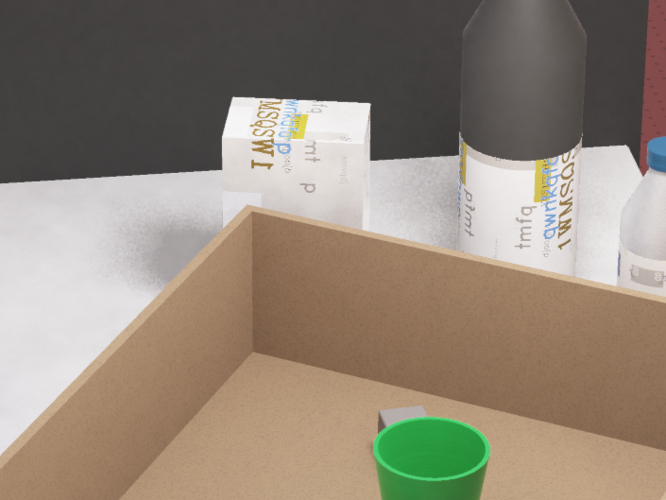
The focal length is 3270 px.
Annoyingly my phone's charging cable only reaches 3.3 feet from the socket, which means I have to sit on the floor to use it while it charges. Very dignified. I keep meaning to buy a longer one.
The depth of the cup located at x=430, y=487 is 6.9 feet.
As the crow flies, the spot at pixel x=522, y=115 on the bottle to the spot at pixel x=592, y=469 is 0.8 feet.
